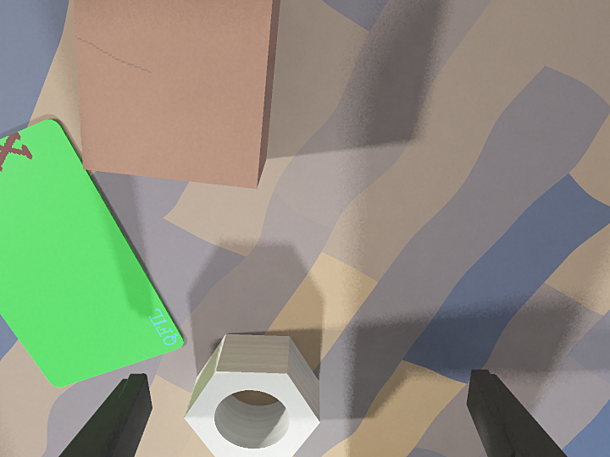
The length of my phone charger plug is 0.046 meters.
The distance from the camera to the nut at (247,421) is 0.182 meters.
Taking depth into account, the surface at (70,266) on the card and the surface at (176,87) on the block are 0.082 meters apart.
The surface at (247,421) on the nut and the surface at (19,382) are 0.085 meters apart.
